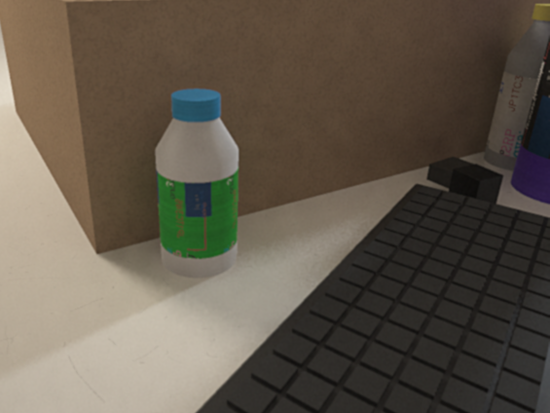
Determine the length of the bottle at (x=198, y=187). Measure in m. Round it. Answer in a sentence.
It's 0.12 m long.
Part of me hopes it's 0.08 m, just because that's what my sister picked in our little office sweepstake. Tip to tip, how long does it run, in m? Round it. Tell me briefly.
Somewhere around 0.12 m.
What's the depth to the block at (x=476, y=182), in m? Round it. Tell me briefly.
Estimated at 0.41 m.
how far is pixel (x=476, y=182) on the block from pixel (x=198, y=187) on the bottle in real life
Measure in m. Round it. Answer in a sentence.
That's roughly 0.25 m.
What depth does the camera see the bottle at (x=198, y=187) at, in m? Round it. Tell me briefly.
Maybe 0.3 m.
